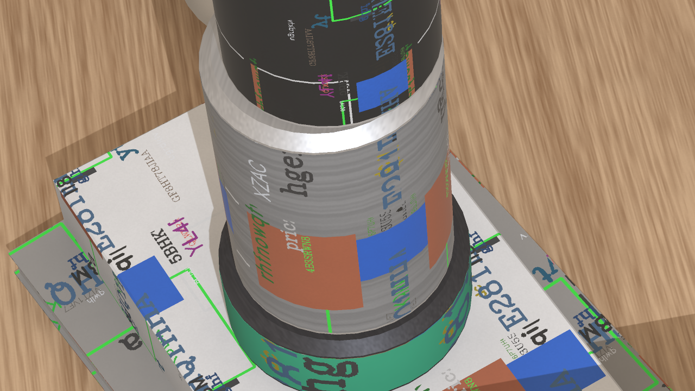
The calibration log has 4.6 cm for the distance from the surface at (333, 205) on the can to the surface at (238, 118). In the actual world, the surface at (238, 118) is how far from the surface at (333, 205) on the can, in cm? 4.6
